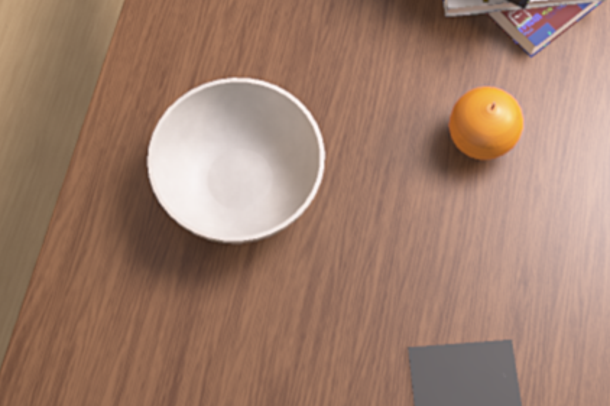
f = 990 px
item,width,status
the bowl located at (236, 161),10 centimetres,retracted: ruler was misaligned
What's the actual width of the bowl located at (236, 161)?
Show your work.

Depth ≈ 78.7 cm
Edges: (149, 160), (323, 160)
Span in pixels = 323 − 149 = 174 px
True span = depth × span in pixels ÷ focal length = 78.7 × 174 ÷ 990 = 13.8 cm
